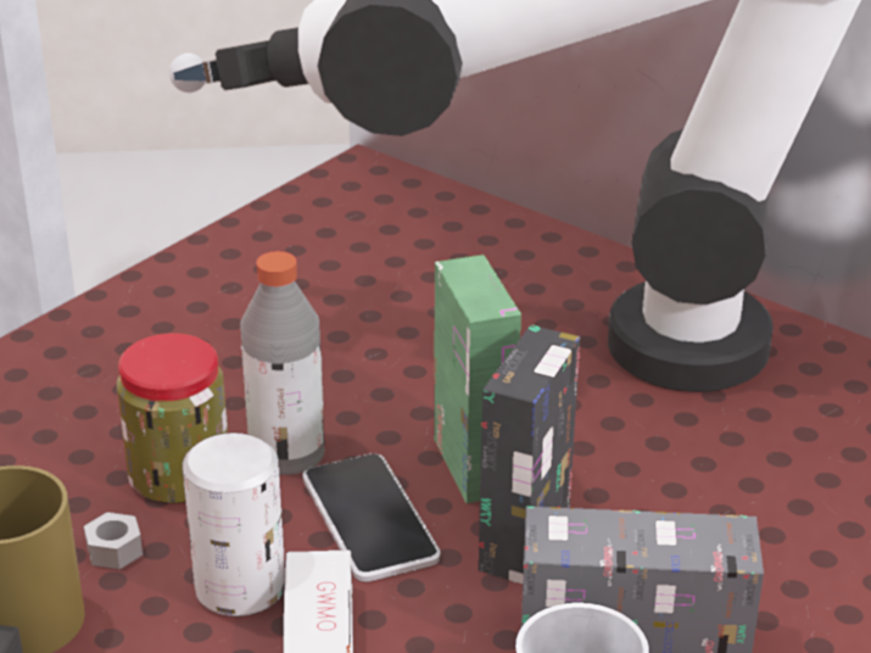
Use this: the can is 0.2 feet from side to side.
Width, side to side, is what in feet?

0.2 feet

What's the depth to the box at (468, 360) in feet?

roughly 4 feet

